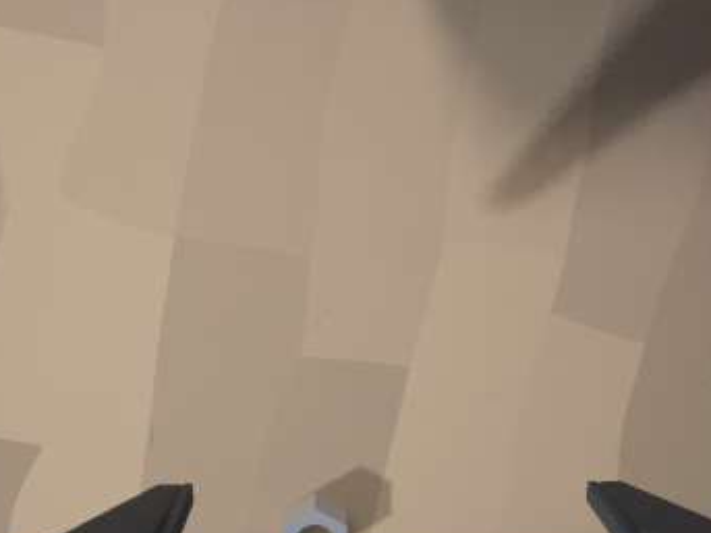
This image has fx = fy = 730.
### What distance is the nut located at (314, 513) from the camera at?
18.2 centimetres

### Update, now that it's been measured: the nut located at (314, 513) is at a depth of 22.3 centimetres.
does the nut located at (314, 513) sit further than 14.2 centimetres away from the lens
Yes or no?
Yes

